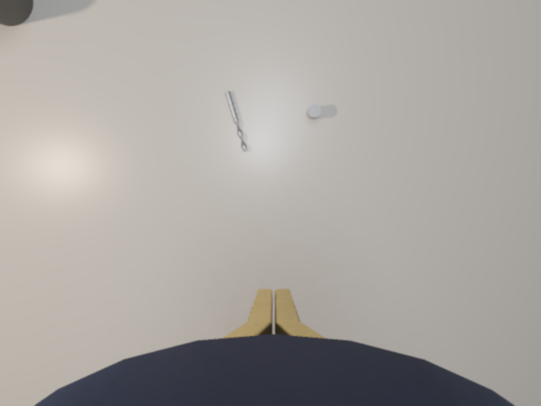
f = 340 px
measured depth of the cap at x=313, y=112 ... 381 mm
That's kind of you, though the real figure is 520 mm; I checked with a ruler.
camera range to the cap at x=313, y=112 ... 520 mm
